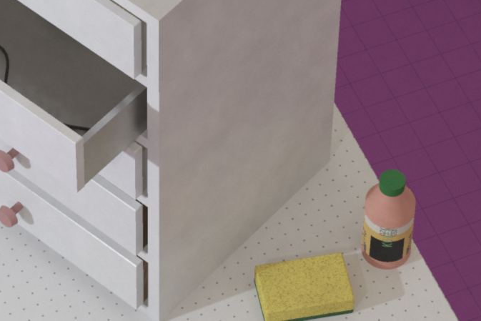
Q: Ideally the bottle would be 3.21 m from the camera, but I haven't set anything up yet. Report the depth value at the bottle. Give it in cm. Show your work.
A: True size ≈ 5.7 cm
Endpoints: (364, 217), (413, 221)
Size in the image = √((413 - 364)² + (221 - 217)²) = 49 px
Focal length ≈ 3040 px
Depth = focal length · true size / size in the image = 3040 · 5.7 / 49 = 353.6 cm
